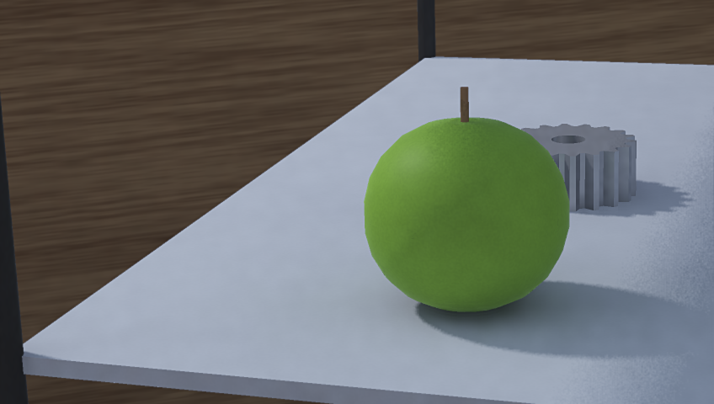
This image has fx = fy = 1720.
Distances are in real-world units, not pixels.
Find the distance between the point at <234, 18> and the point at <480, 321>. approximately 0.57m
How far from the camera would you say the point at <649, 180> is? approximately 0.644m
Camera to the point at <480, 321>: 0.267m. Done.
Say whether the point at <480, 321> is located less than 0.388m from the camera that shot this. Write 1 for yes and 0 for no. 1
